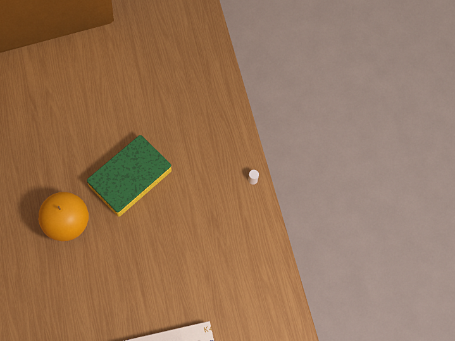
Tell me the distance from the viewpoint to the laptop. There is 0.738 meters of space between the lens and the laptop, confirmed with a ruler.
0.738 meters.
